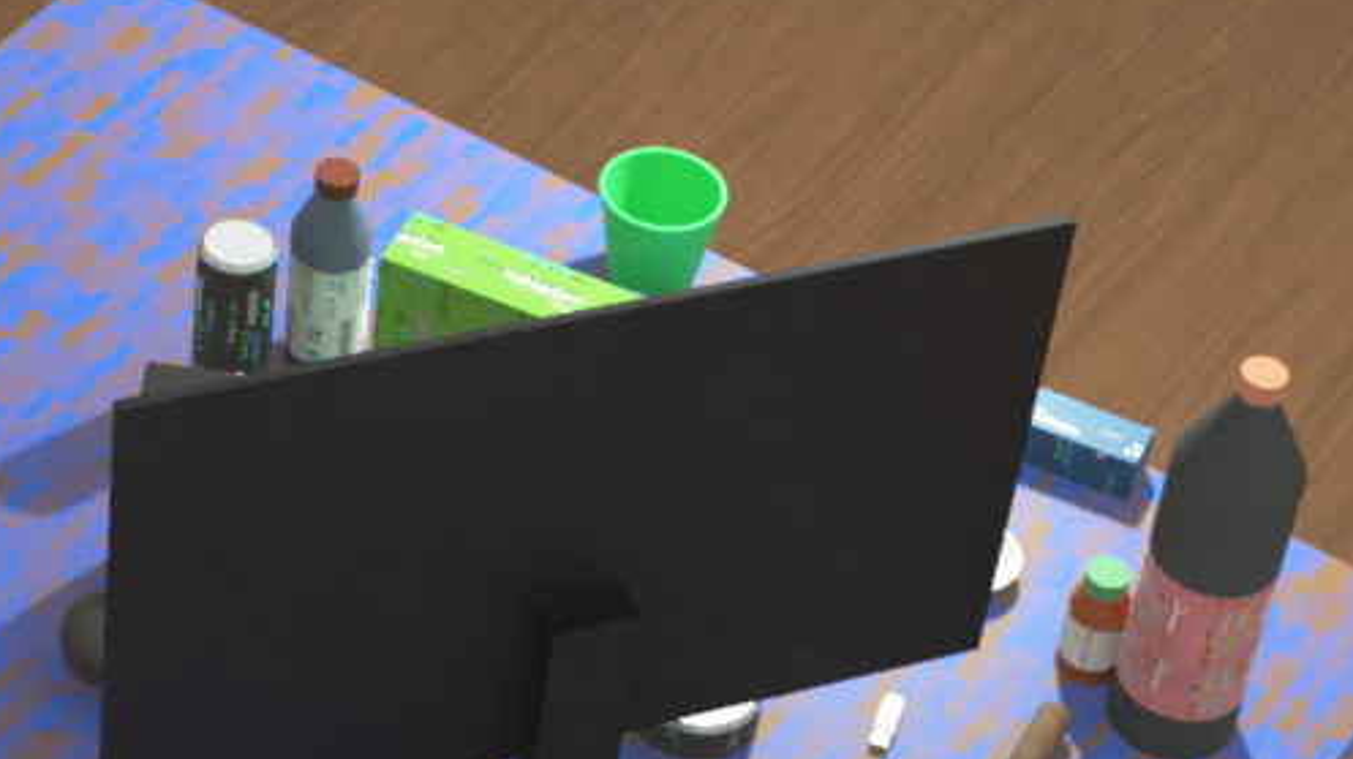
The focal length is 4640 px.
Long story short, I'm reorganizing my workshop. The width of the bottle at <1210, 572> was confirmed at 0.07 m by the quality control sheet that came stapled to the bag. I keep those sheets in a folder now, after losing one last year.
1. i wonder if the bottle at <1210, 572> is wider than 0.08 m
No
